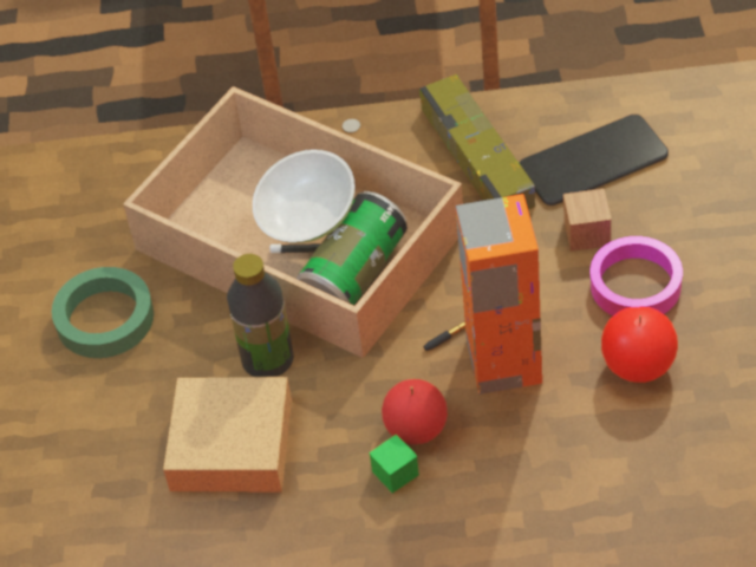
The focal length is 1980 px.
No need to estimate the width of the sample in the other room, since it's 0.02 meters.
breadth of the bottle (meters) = 0.05
